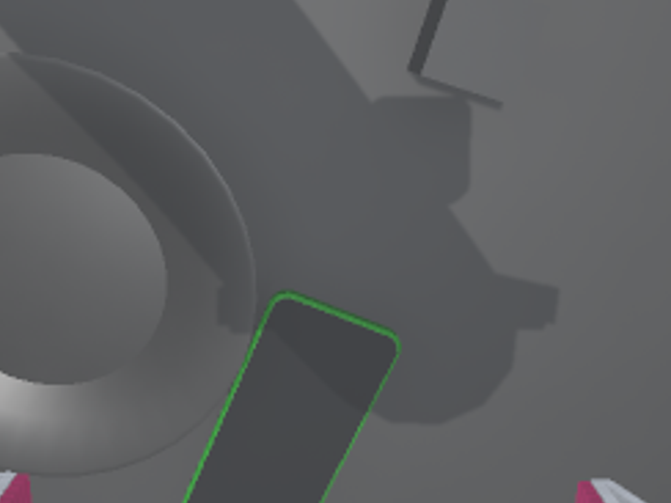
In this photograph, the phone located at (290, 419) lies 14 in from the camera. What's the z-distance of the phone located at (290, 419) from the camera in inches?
14 in

